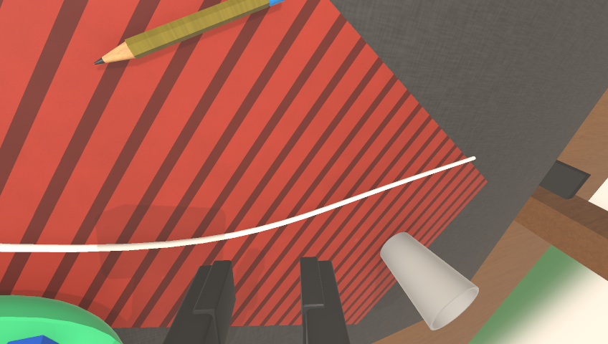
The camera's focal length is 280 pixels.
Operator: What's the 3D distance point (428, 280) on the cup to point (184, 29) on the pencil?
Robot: ~32.6 centimeters.
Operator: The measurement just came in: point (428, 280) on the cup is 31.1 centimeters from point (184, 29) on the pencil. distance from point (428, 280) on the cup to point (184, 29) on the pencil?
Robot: 31.1 centimeters.
